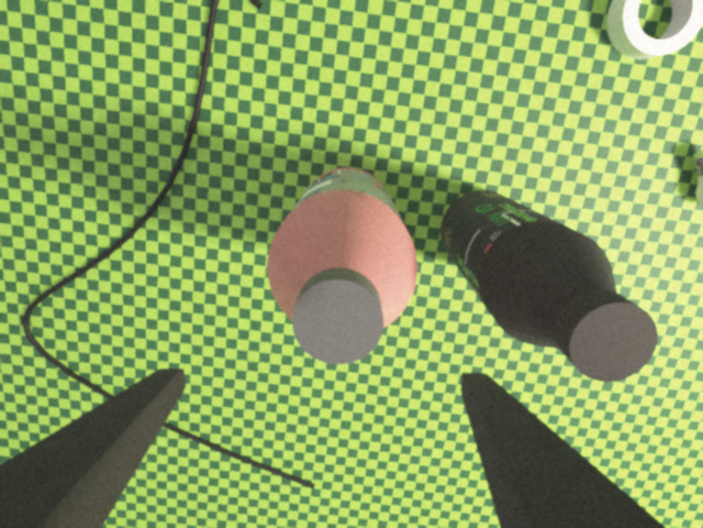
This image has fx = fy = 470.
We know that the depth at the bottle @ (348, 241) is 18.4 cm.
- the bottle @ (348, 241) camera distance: 18.4 cm.
